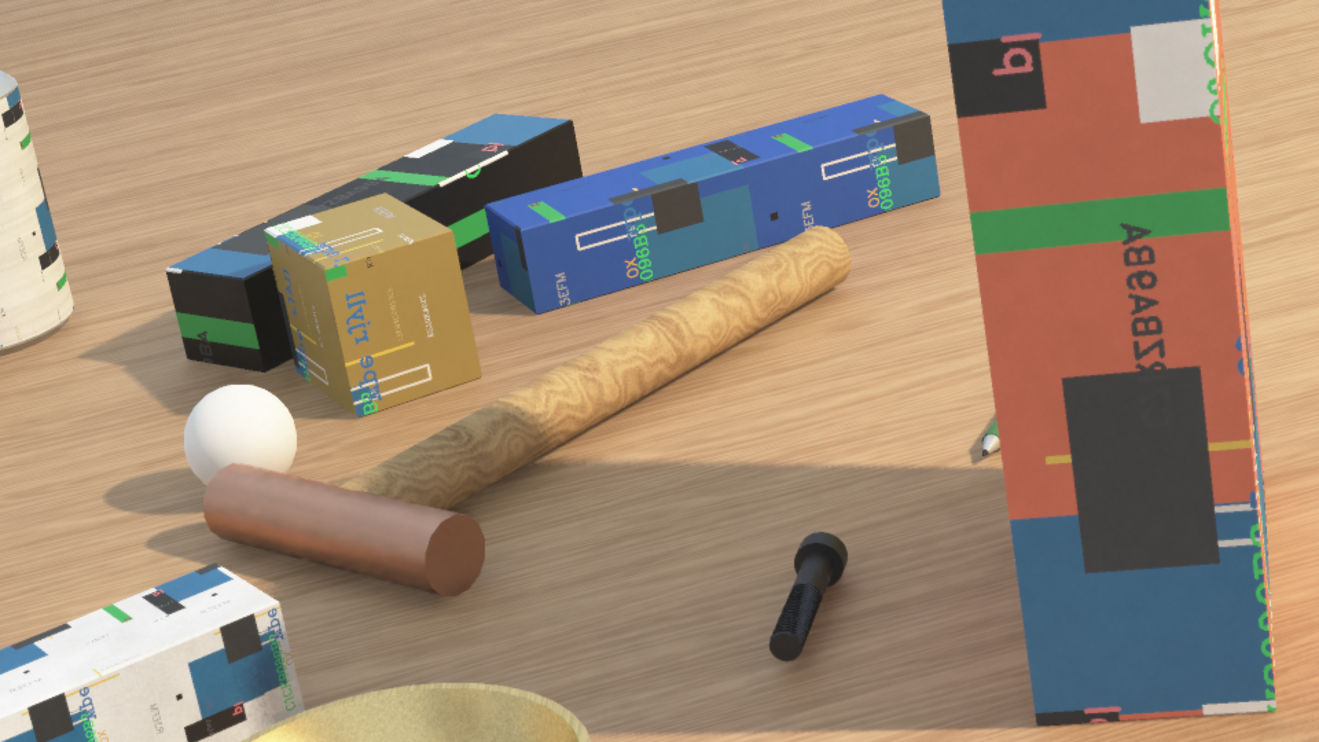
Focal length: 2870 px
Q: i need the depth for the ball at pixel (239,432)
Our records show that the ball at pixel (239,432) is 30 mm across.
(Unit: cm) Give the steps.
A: True size = 3.0 cm (your figure)
Endpoints: (184, 440), (293, 423)
Size in the image = sqrt((293 - 184)^2 + (440 - 423)^2) = 110 px
Distance = focal length * true size / size in the image = 2870 * 3.0 / 110 = 78.3 cm
